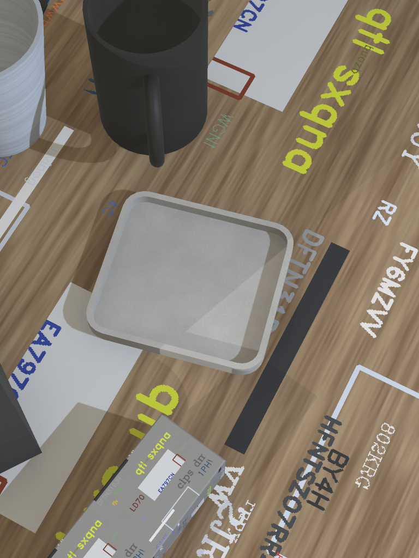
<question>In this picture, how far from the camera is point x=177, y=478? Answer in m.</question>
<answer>0.565 meters</answer>
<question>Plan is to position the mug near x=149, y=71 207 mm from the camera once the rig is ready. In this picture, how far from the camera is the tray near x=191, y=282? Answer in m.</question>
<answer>0.652 meters</answer>
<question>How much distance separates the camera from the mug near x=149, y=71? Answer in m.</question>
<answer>0.605 meters</answer>
